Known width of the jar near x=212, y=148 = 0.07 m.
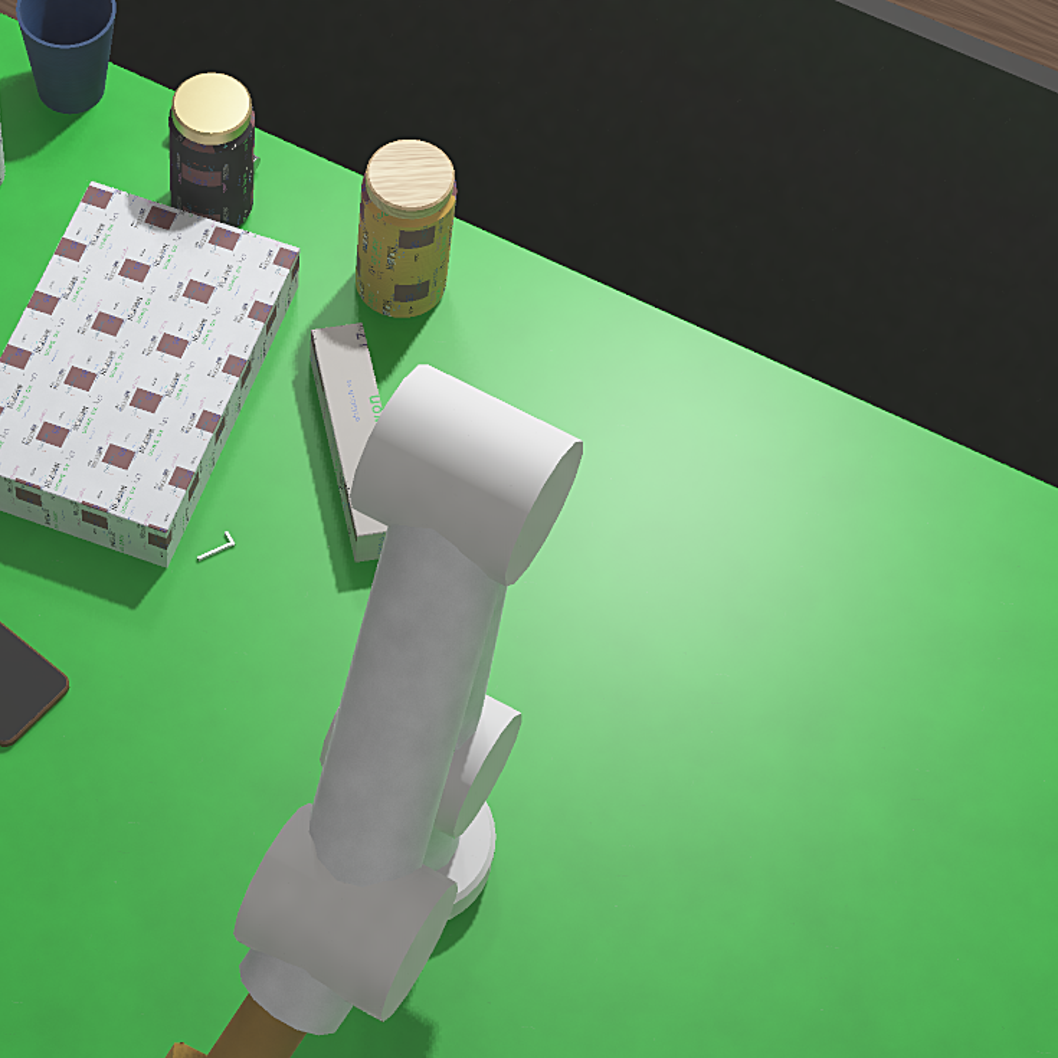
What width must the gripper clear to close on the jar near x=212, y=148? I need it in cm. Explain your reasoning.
Actual size ≈ 7.0 cm, as given
So the width is 7.0 cm.
